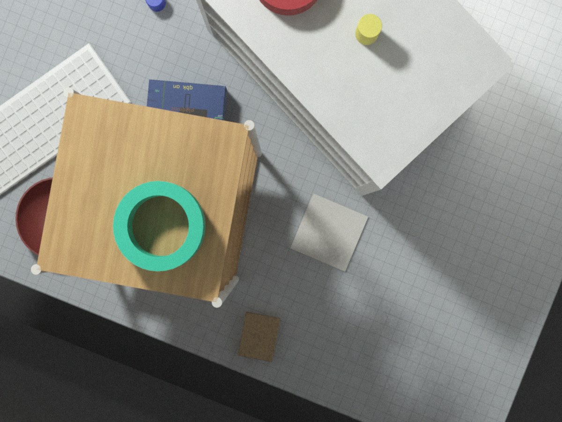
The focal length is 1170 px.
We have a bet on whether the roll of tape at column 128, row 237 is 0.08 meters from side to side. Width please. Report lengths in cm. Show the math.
Depth ≈ 143.4 cm
Edges: (117, 244), (200, 206)
Size in the image = √((200 - 117)² + (244 - 206)²) = 91 px
True size = depth · size in the image / focal length = 143.4 · 91 / 1170 = 11.2 cm
